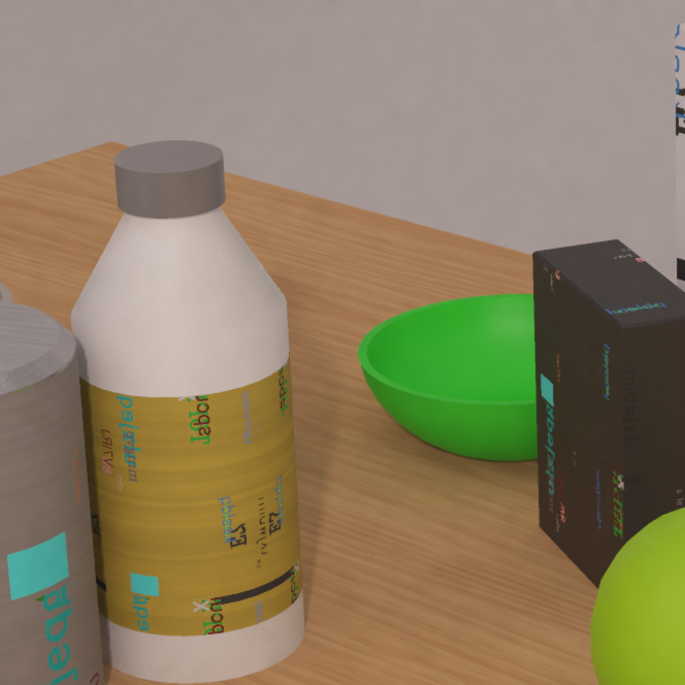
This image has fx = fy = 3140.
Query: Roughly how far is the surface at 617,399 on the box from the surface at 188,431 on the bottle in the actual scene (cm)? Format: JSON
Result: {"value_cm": 12.5}
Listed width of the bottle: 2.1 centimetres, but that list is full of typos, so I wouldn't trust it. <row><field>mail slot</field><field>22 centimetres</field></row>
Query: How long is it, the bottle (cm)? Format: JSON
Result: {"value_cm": 15.4}
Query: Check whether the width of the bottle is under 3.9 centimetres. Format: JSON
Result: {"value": false}
